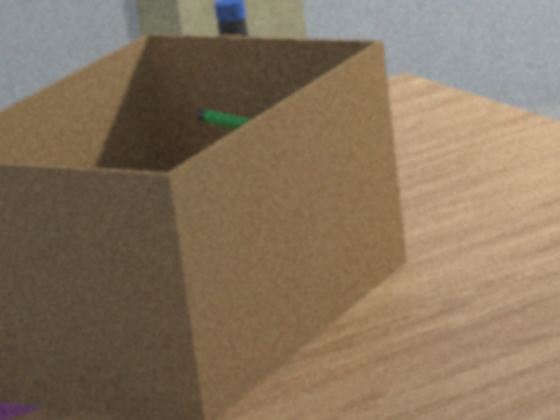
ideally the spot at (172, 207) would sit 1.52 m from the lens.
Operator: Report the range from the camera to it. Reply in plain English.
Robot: The depth of the spot at (172, 207) is 1.78 m.
